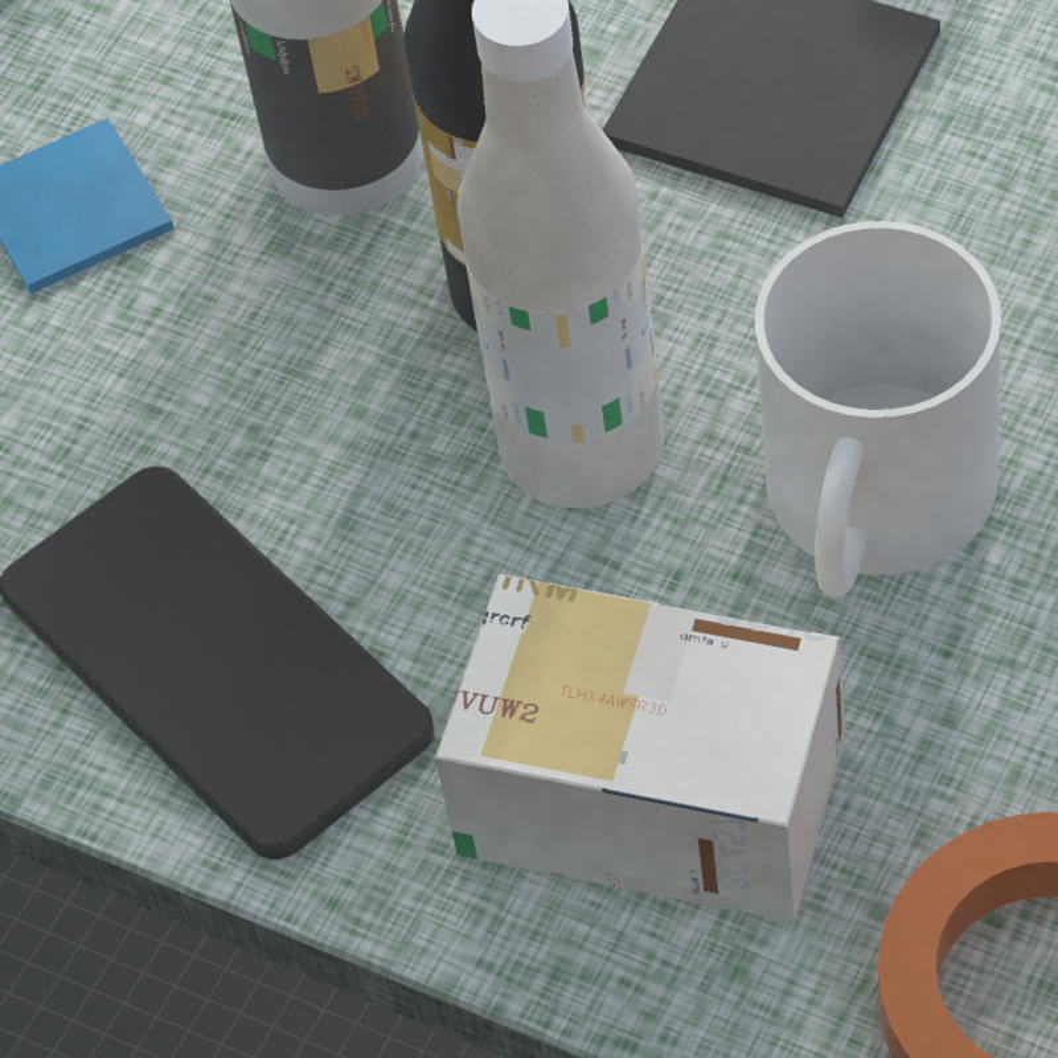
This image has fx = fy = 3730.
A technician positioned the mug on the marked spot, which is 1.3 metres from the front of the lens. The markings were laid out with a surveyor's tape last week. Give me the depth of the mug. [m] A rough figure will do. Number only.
1.3
